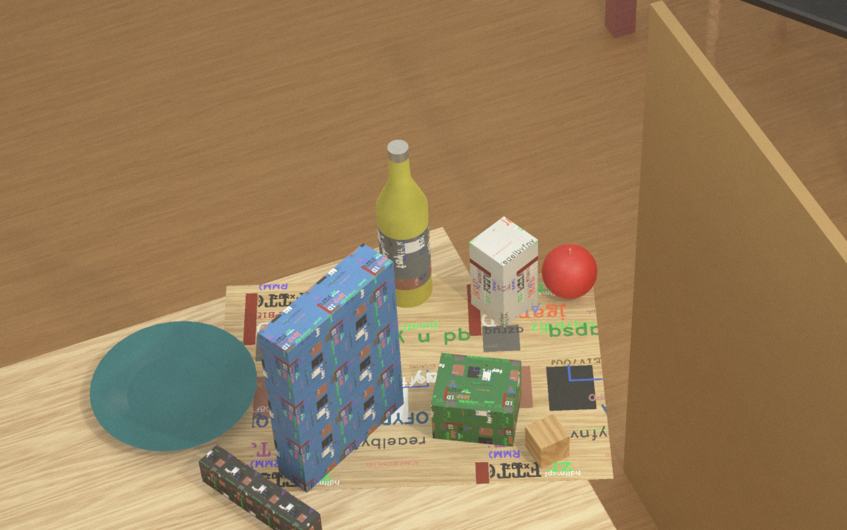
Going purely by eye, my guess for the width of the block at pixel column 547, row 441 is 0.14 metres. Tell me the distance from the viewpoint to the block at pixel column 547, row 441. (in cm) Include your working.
Physical size ≈ 6.0 cm
Opposite edges: (528, 449), (566, 432)
Size in pixels = √((566 - 528)² + (449 - 432)²) = 42 px
Focal length ≈ 1980 px
Depth = focal length · physical size / size in pixels = 1980 · 6.0 / 42 = 282.9 cm
